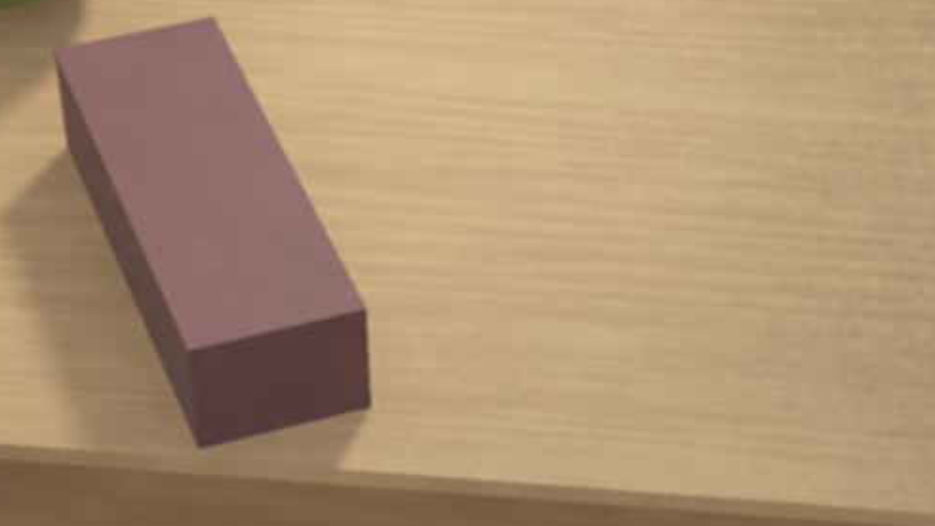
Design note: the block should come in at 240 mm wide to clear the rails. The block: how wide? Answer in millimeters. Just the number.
39
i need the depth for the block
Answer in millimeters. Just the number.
539
